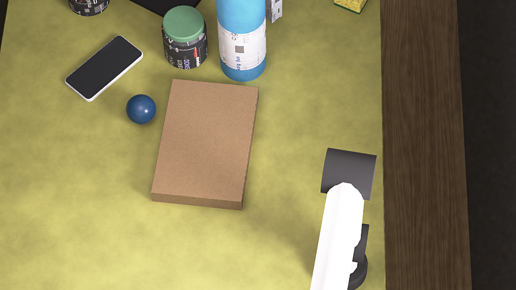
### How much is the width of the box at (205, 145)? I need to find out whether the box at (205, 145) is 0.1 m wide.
approx. 0.16 m

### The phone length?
approx. 0.15 m

